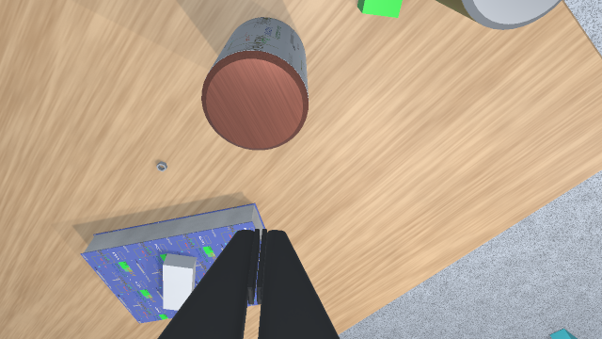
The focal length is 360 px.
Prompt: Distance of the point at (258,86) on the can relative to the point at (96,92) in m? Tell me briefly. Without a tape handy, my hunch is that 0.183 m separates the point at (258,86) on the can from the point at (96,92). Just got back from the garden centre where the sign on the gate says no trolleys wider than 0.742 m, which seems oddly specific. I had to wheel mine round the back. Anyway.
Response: It comes to 0.211 m.

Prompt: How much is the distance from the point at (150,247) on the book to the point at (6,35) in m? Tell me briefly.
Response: Around 0.253 m, point to point.

